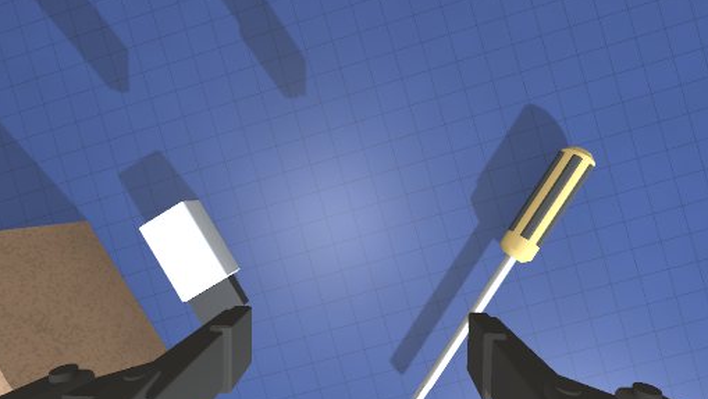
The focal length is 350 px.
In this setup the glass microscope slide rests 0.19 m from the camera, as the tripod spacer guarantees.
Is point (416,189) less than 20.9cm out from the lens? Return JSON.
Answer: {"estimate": true}
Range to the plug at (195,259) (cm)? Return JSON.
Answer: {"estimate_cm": 16.9}
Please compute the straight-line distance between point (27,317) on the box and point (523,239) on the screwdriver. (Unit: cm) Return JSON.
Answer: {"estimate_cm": 20.5}
